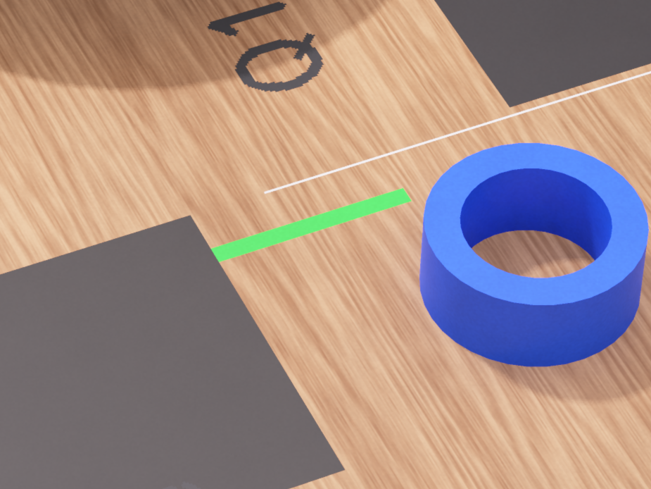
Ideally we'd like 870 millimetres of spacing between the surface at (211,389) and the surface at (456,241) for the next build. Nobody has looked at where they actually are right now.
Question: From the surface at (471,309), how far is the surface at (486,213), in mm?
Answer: About 33 millimetres.

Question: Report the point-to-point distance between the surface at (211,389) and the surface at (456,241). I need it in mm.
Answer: About 60 millimetres.

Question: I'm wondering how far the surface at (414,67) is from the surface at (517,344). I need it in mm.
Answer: About 92 millimetres.

